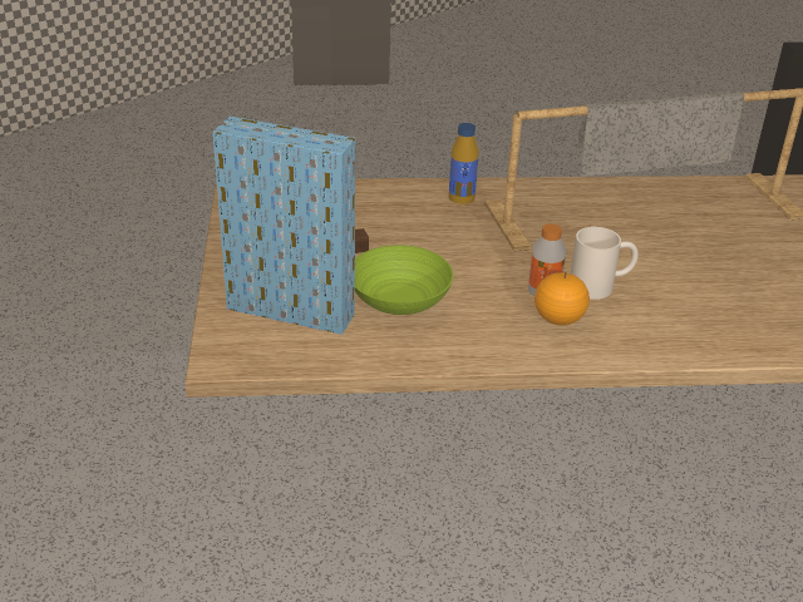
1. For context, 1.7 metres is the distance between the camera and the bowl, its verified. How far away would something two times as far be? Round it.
3.4 metres
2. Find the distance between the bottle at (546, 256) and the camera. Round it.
1.6 metres
